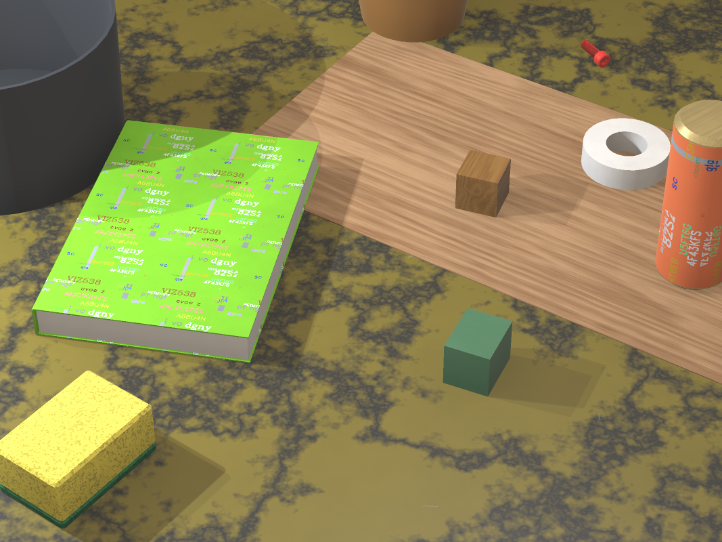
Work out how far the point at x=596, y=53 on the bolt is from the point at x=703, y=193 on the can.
304 mm
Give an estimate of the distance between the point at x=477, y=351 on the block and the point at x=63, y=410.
273 mm
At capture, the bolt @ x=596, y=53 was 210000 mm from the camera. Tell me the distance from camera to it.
About 1497 mm, going by the photo. Is 210000 mm a typo?
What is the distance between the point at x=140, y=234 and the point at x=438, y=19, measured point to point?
364 mm
